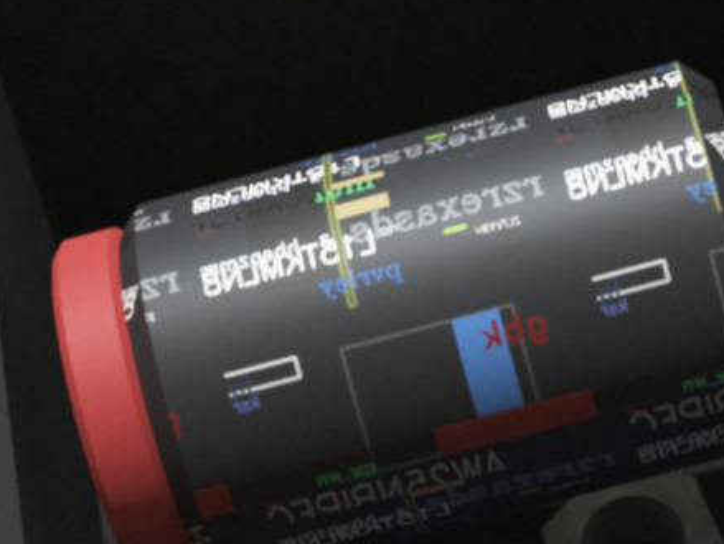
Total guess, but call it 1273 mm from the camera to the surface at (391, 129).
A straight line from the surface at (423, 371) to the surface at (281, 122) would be 198 mm long.
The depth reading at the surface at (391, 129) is 910 mm.
